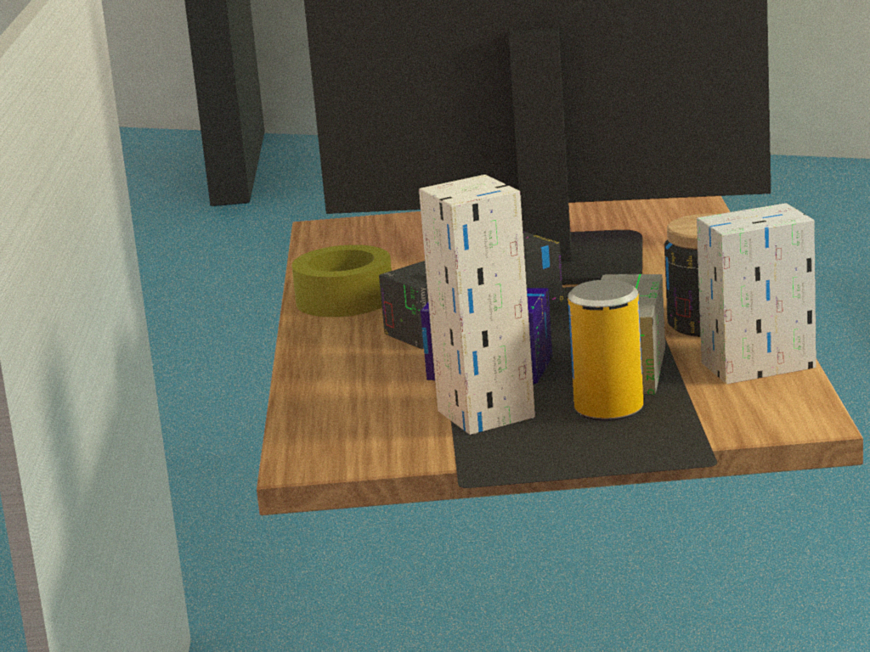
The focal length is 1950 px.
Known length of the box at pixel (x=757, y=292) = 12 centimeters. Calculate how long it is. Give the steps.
True size = 12.0 cm, as given
There's nothing to calculate: the length is 12.0 cm.
